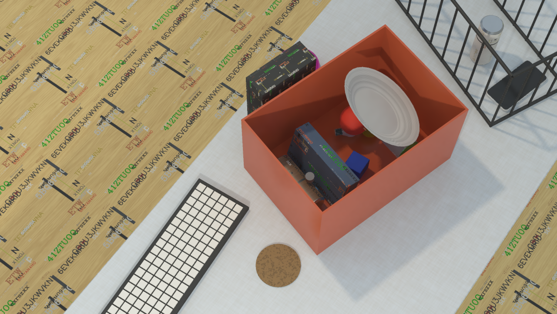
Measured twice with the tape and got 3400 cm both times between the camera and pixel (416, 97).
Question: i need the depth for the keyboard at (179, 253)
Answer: Approximately 197 cm.

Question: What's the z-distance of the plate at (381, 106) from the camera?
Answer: Approximately 196 cm.

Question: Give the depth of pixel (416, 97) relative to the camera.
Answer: 3400 cm can't be right. It looks like about 205 cm.

